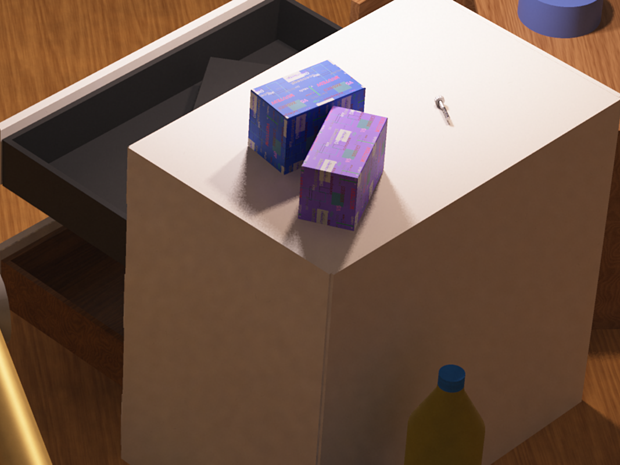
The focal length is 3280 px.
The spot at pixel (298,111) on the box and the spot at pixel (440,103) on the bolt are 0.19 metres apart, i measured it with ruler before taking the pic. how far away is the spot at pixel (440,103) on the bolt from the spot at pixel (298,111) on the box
Measured point to point, the spot at pixel (298,111) on the box and the spot at pixel (440,103) on the bolt are 0.19 metres apart.
